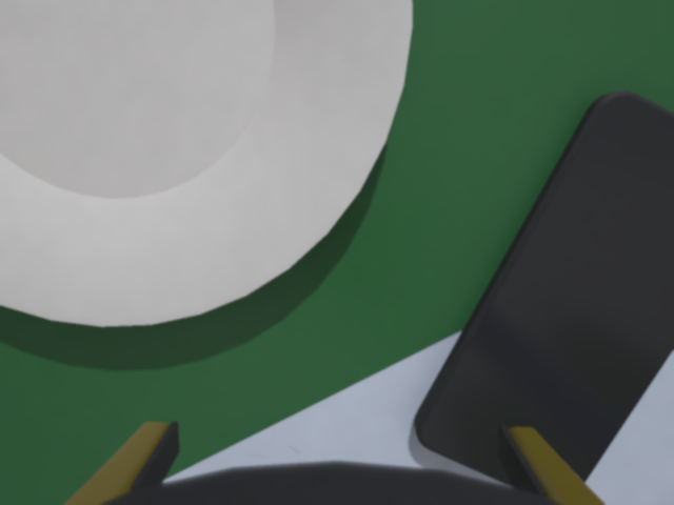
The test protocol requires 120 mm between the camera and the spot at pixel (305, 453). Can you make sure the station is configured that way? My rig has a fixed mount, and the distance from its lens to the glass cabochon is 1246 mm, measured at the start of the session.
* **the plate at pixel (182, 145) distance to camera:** 163 mm
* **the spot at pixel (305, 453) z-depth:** 190 mm
